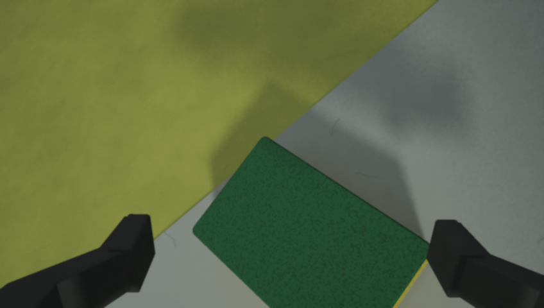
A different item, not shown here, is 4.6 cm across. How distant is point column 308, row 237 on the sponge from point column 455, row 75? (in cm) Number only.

13.2

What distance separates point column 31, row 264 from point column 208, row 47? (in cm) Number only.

21.7

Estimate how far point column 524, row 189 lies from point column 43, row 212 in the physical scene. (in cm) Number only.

33.3

